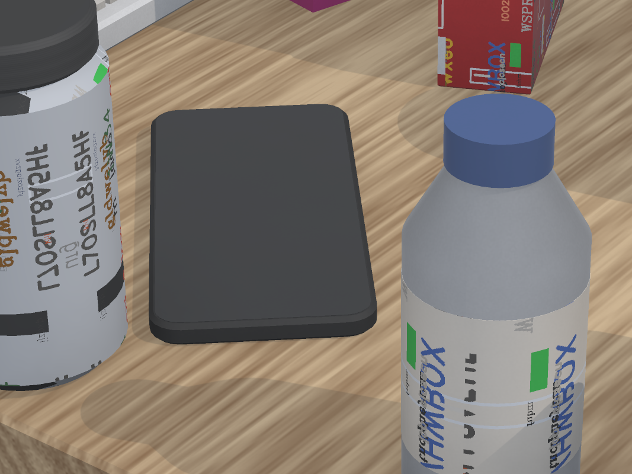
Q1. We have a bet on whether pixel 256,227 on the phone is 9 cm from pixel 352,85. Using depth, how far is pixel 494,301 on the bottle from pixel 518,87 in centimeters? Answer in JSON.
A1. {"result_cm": 28}

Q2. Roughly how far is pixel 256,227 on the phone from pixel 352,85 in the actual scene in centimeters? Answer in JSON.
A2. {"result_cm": 13}

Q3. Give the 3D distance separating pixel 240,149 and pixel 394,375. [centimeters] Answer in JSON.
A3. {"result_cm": 15}

